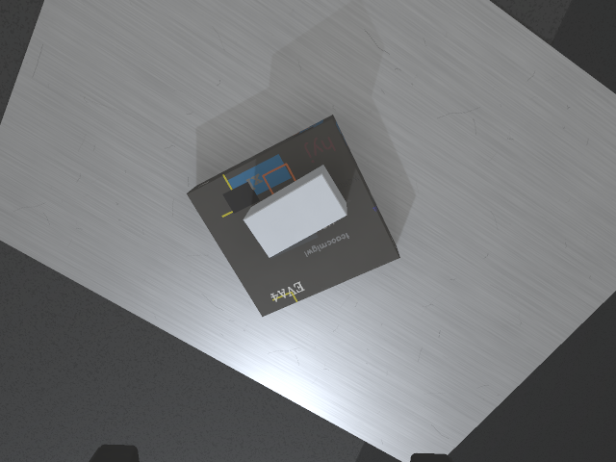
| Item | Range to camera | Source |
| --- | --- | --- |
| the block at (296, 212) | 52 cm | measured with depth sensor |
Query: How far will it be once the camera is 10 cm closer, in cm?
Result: Going by the figure you gave, it's 42 cm.
